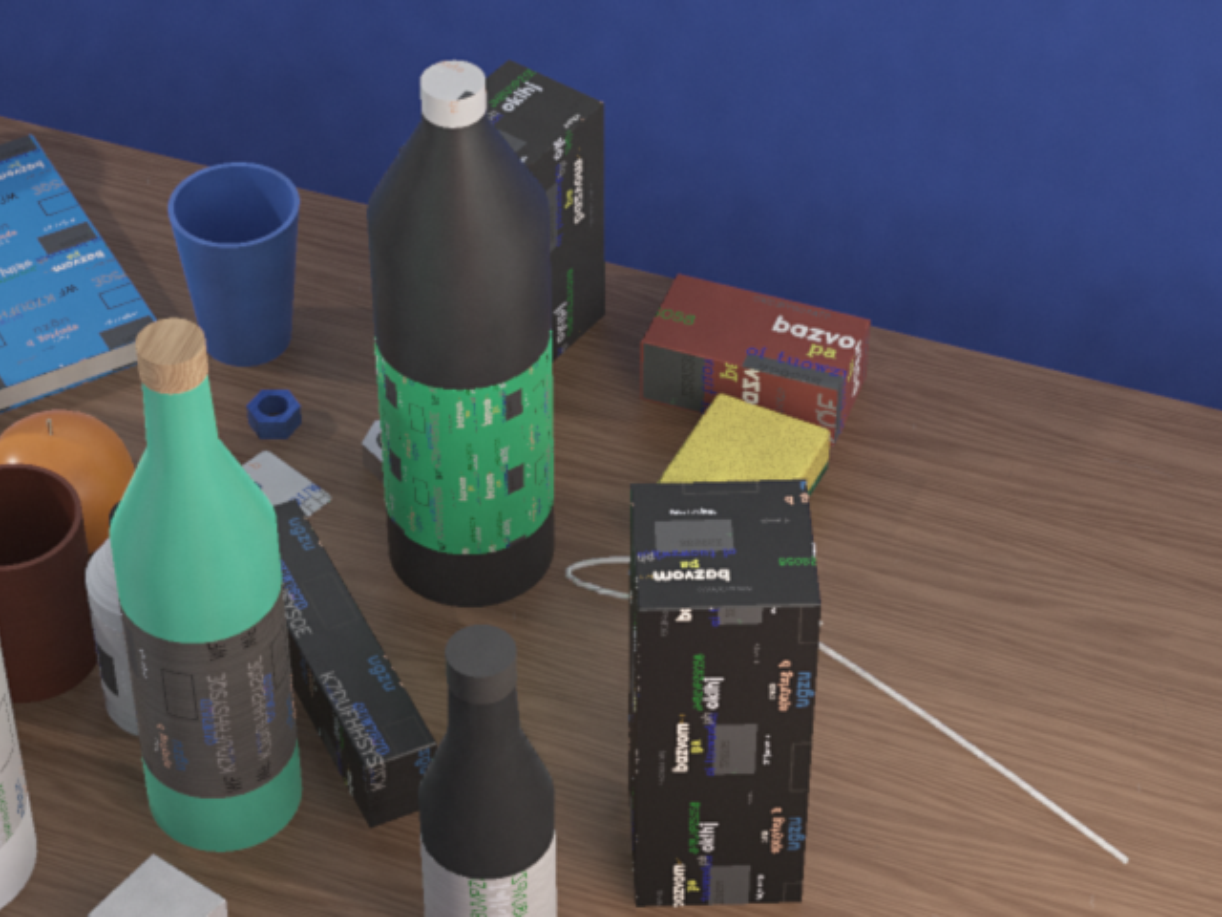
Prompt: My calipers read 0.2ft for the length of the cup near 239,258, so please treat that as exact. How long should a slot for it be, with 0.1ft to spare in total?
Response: 0.3ft

